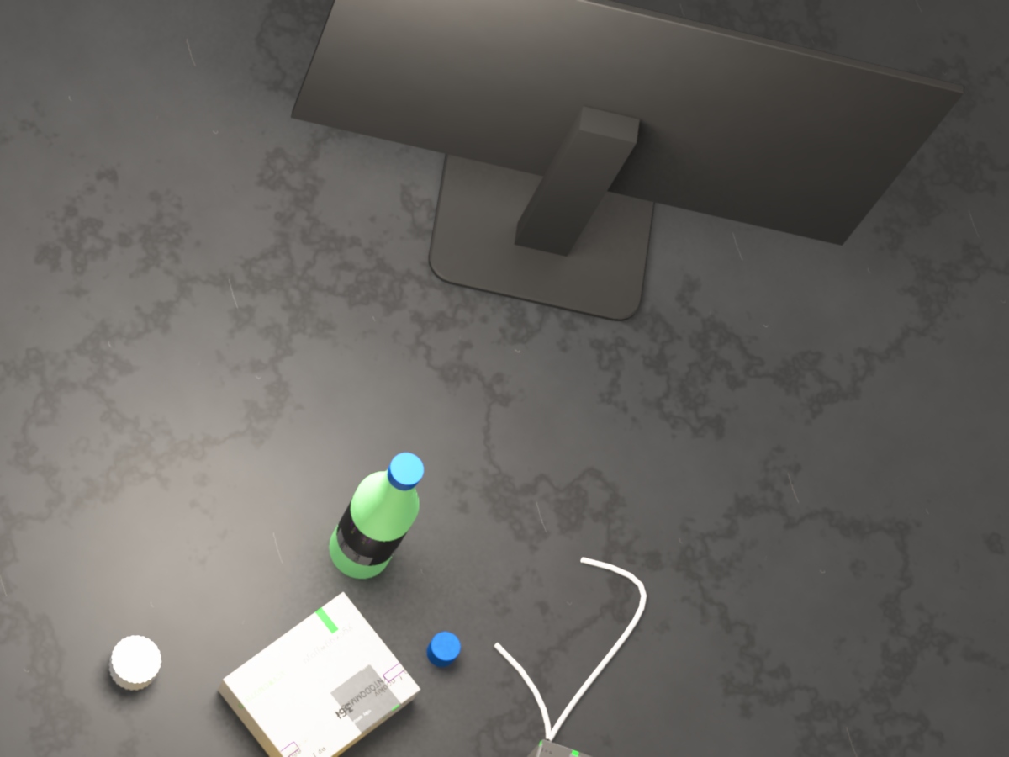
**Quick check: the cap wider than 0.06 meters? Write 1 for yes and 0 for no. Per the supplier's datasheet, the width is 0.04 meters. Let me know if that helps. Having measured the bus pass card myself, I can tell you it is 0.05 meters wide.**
0.

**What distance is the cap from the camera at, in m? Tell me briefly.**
That's 2.74 meters.

